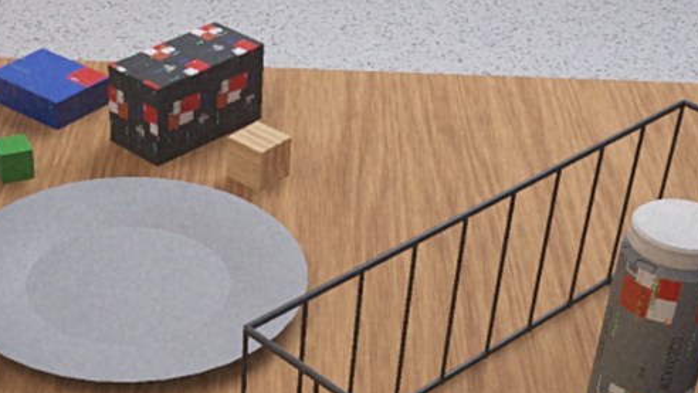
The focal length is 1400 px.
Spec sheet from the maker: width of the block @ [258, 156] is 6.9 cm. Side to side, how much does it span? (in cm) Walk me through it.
Physical size = 6.9 cm (given)
No estimate is needed, so the answer is 6.9 cm.
